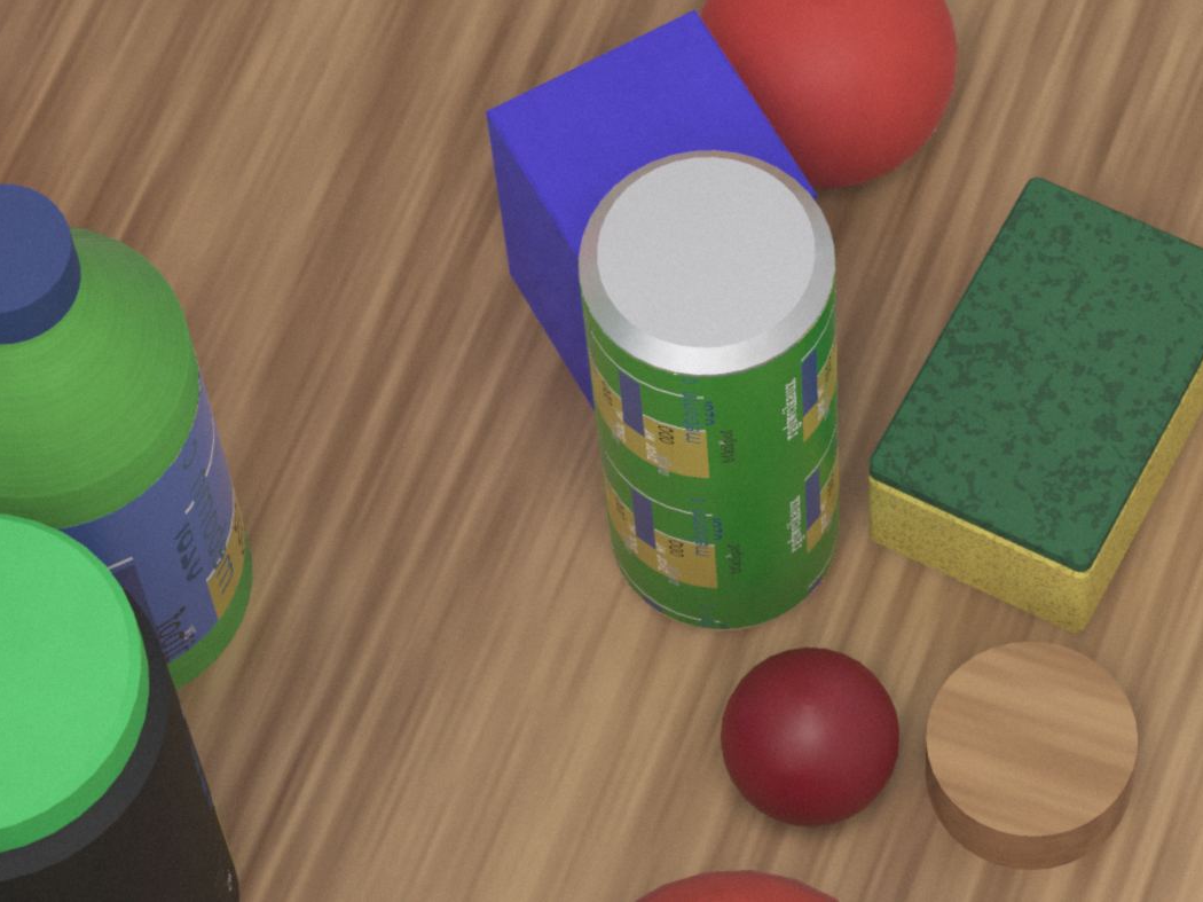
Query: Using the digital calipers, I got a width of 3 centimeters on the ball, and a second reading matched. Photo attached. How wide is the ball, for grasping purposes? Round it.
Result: The stated value is 3 centimeters.
